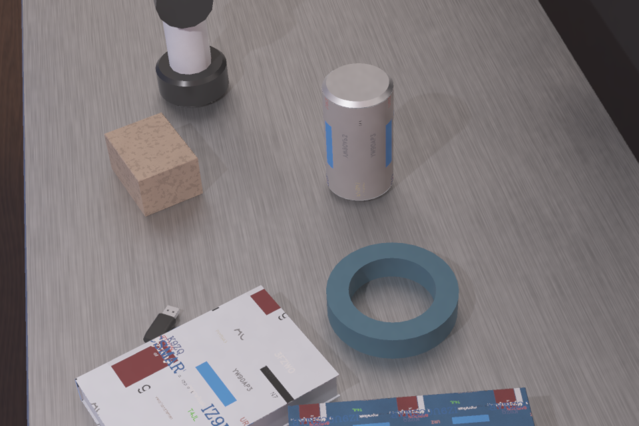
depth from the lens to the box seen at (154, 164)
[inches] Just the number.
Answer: 43.2
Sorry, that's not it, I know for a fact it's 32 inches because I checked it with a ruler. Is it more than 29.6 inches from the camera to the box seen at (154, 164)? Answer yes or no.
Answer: yes
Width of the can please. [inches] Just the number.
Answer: 1.9
